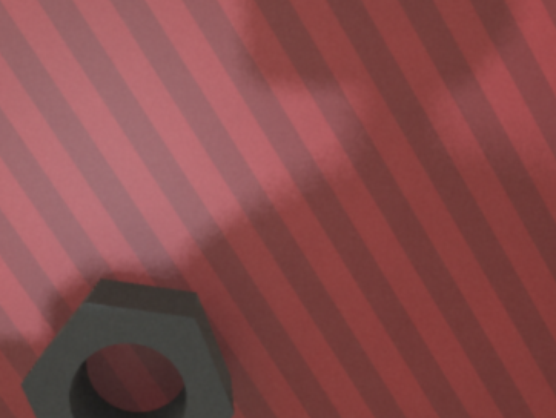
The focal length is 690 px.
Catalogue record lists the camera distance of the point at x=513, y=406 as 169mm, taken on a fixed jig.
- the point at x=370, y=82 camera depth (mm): 155
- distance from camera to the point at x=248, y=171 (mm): 155
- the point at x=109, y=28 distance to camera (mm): 147
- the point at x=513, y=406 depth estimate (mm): 169
